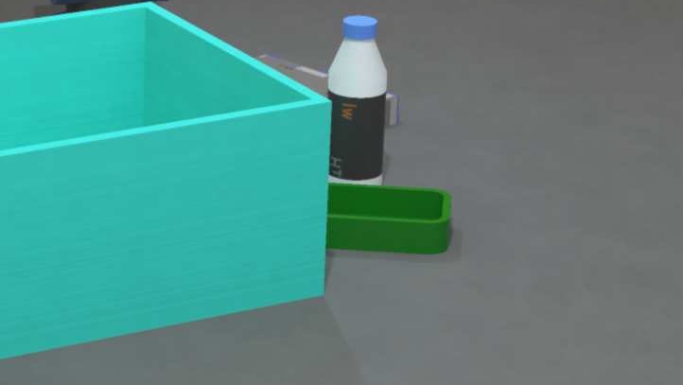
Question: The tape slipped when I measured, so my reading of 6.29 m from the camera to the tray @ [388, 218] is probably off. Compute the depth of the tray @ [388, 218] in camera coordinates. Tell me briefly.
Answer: The camera sees the tray @ [388, 218] at a depth of 2.96 m.

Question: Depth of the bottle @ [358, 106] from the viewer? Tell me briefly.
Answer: Along the camera's viewing axis, the bottle @ [358, 106] is 3.06 m out.

